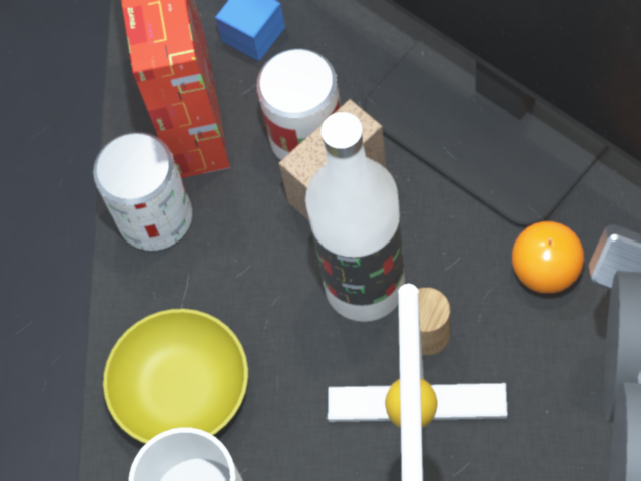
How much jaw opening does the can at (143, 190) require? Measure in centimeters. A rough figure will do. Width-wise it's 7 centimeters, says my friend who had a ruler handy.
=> 7 centimeters
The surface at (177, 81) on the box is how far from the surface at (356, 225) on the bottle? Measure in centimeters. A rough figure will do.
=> approx. 22 centimeters
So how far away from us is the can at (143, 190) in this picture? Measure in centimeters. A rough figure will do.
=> approx. 125 centimeters
